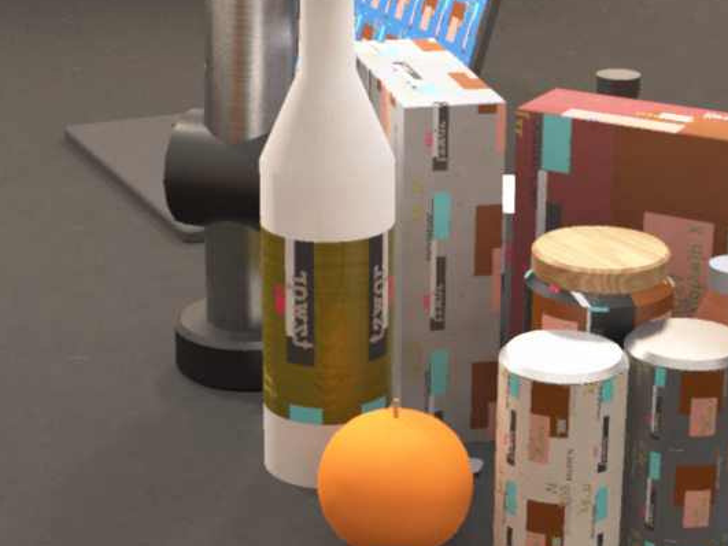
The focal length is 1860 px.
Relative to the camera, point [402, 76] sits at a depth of 111.6 centimetres.
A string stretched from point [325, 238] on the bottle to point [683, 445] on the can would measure 22.5 centimetres.
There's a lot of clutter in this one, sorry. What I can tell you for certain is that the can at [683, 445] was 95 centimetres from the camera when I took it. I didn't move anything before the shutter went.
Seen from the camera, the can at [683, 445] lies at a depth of 95 centimetres.
